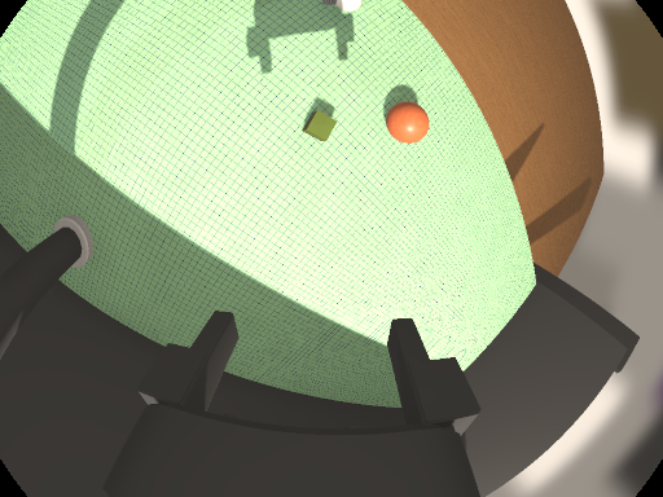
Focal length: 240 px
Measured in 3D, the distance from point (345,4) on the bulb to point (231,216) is 0.36 m.
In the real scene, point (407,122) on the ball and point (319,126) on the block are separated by 0.12 m, point to point.
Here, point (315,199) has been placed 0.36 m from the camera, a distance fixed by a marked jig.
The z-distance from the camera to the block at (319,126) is 0.29 m.
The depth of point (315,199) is 0.36 m.
